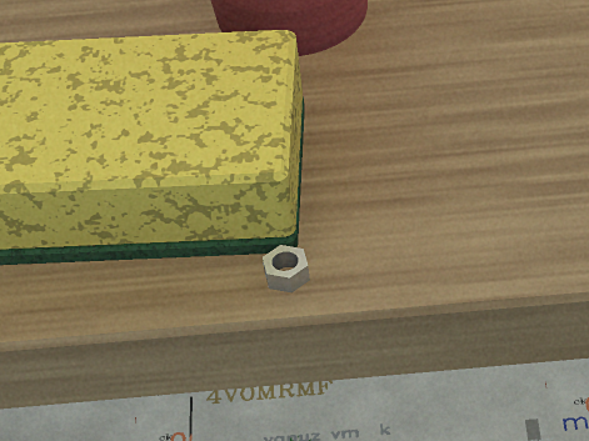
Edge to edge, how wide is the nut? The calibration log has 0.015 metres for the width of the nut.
0.015 metres
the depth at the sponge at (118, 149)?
That's 0.621 metres.
